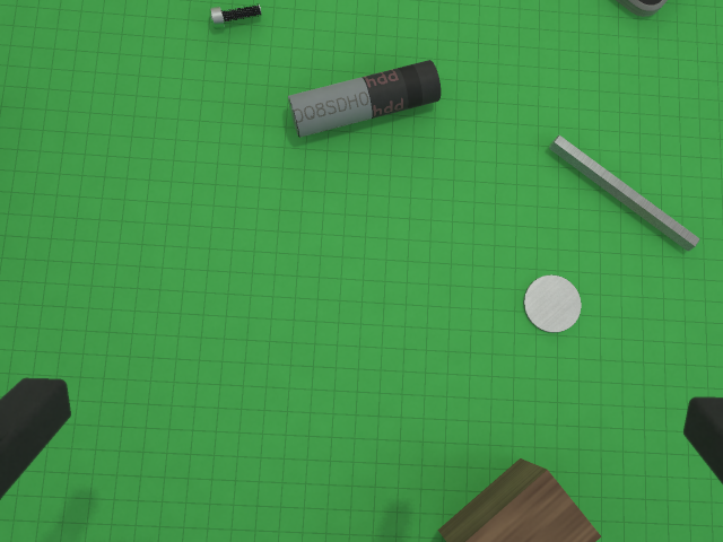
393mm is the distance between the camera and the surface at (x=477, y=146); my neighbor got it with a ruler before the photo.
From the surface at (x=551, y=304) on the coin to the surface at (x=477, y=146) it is 103mm.
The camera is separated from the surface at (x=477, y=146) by 393mm.
